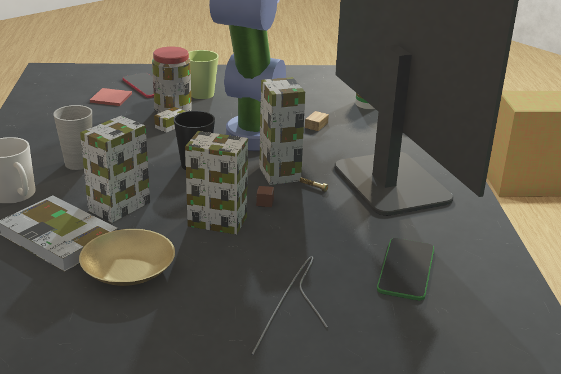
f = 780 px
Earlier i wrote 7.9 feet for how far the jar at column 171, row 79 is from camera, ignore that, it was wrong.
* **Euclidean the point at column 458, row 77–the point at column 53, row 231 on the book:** 2.4 feet
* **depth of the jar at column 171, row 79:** 5.7 feet
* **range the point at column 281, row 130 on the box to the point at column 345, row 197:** 0.6 feet
